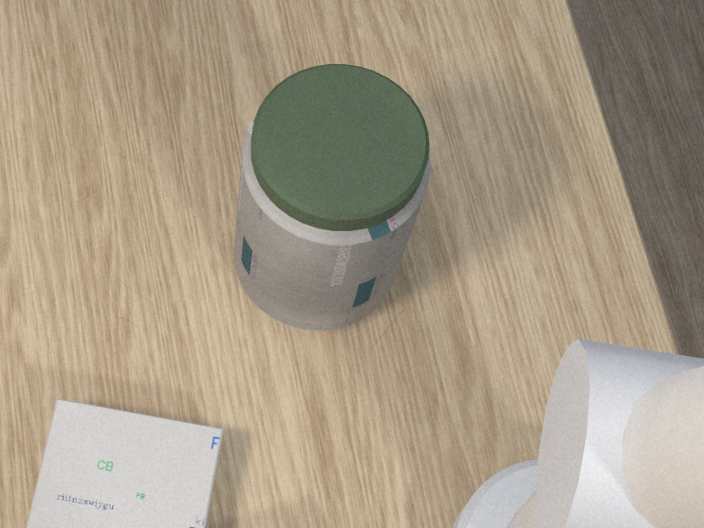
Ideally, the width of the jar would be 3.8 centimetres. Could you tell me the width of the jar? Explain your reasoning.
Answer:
Depth ≈ 63.9 cm
Edge pixels: (241, 168), (413, 225)
Apparent span = √((413 - 241)² + (225 - 168)²) = 181 px
Focal length ≈ 1420 px
Real span = depth × apparent span / focal length = 63.9 × 181 / 1420 = 8.1 cm
